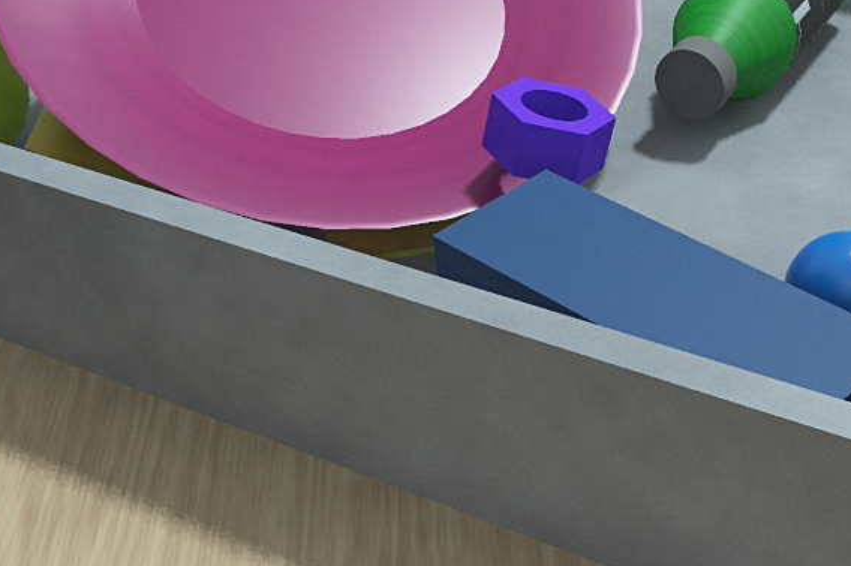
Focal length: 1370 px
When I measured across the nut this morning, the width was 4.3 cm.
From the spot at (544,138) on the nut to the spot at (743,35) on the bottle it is 12.8 cm.
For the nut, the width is 4.3 cm.
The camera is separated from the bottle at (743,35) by 54.8 cm.
